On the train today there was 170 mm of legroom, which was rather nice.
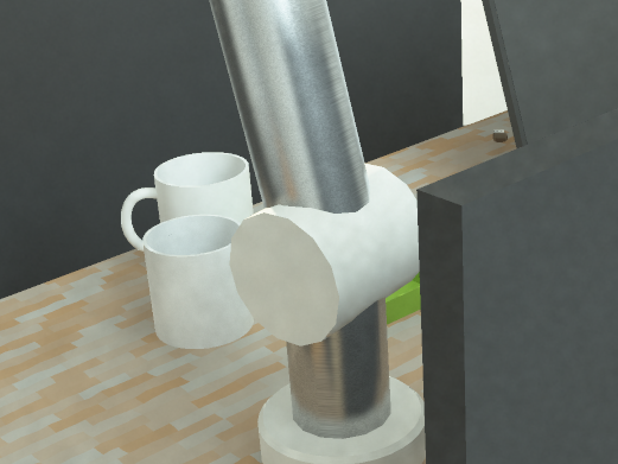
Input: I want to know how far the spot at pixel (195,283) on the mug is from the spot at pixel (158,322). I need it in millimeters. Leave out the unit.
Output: 62
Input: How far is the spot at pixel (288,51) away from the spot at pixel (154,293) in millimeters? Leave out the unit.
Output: 353
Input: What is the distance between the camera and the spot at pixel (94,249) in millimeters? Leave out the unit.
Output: 1540
